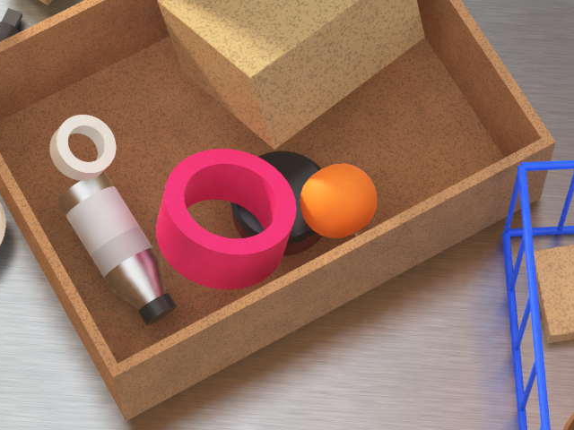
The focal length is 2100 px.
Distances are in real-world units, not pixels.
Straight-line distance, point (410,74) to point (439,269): 0.6 ft.
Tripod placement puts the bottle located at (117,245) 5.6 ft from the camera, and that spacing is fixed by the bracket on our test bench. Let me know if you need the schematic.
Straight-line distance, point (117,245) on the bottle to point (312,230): 0.5 ft.
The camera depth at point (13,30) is 6 ft.
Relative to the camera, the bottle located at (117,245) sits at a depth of 5.6 ft.
